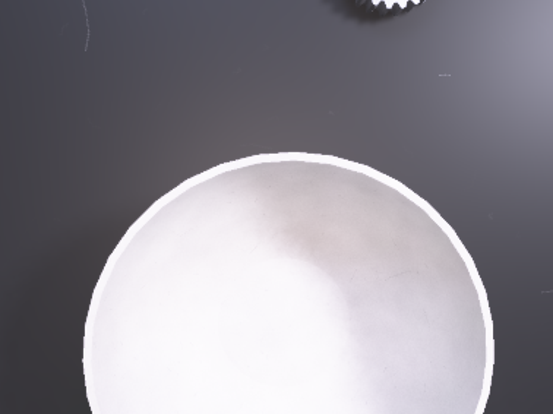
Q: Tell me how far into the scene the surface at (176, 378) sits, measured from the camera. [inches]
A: 10.6
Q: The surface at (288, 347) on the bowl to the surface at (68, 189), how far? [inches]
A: 5.1
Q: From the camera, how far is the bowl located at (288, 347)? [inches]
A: 11.1
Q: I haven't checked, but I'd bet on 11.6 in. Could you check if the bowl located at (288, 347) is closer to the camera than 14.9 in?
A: yes
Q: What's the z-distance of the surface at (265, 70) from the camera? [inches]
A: 11
